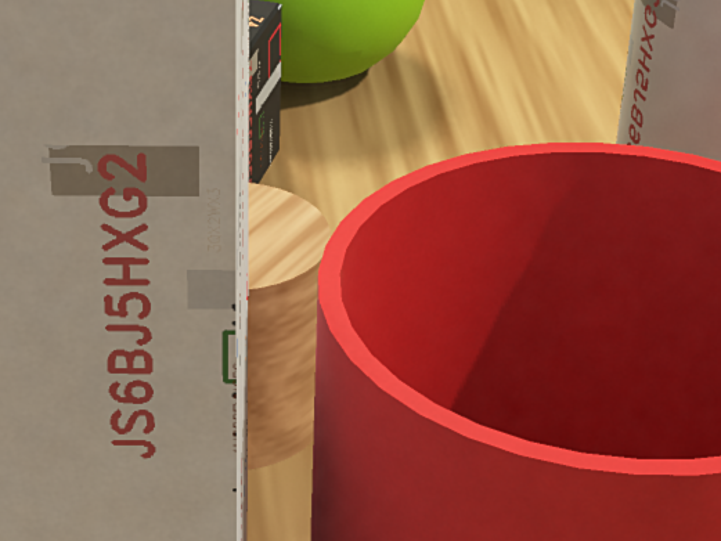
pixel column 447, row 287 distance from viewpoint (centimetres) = 30
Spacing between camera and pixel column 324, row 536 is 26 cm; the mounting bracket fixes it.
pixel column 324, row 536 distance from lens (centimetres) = 26
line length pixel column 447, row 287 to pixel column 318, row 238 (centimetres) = 6.3
